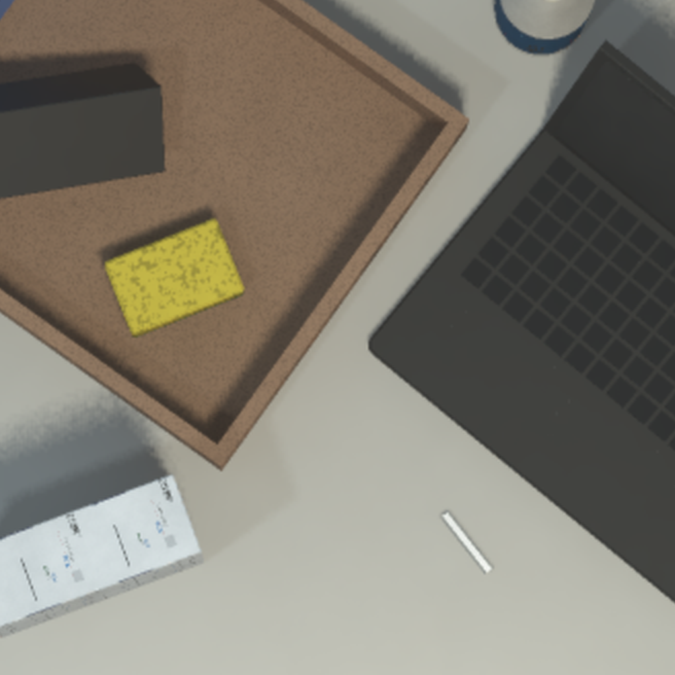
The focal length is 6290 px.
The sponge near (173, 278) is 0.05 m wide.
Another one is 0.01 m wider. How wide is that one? 0.06 m.
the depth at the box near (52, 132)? 3.98 m.
